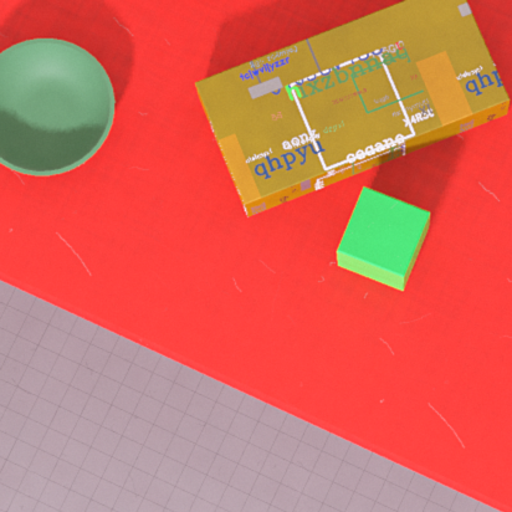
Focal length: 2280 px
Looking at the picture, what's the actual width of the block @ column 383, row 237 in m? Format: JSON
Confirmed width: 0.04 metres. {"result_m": 0.04}
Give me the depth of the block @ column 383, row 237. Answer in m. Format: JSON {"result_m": 1.2}
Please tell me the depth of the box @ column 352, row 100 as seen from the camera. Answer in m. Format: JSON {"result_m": 1.22}
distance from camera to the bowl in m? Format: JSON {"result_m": 1.25}
